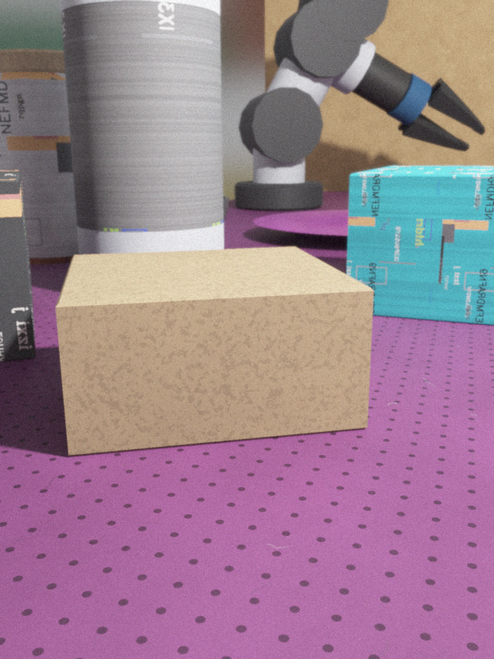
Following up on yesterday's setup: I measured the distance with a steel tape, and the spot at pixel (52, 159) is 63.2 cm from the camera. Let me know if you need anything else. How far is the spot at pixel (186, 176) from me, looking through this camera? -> 48.1 cm.
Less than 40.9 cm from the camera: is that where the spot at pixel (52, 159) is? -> No.
